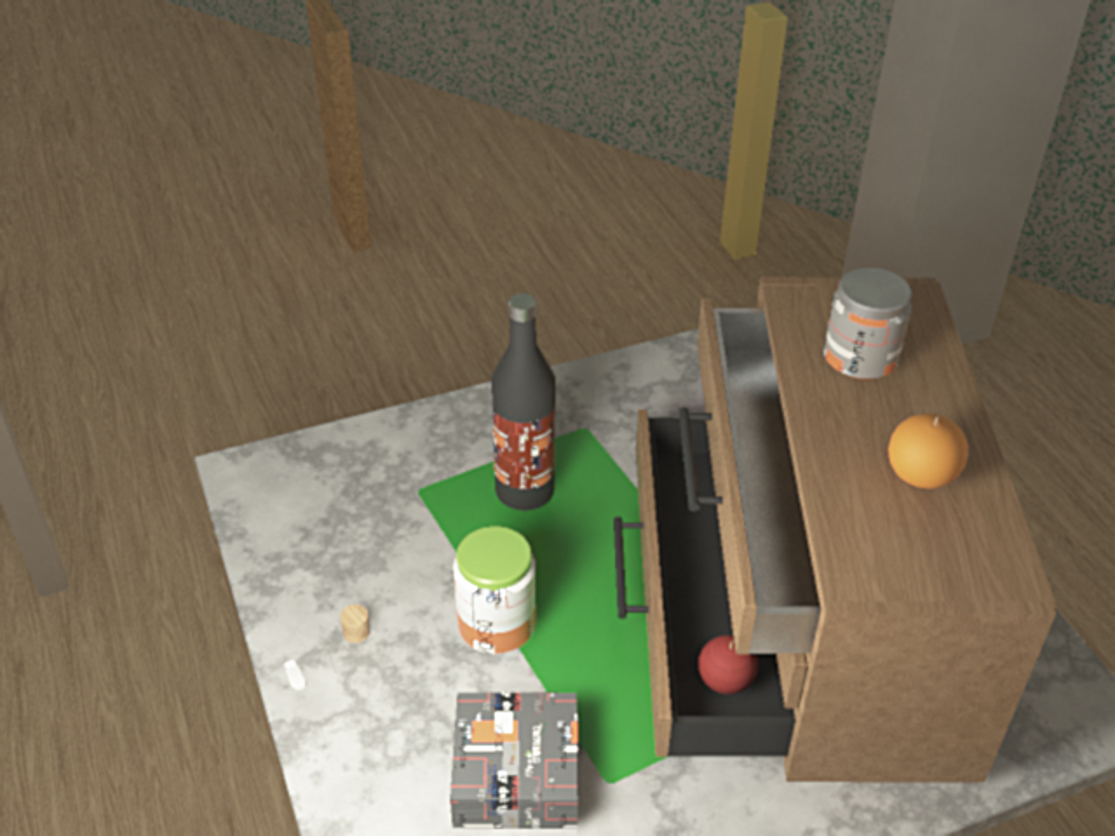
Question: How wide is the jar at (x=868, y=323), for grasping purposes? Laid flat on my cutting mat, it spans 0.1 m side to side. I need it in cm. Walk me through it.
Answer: Physical span ≈ 10.0 cm (from the question)
There's nothing to calculate: the width is 10.0 cm.
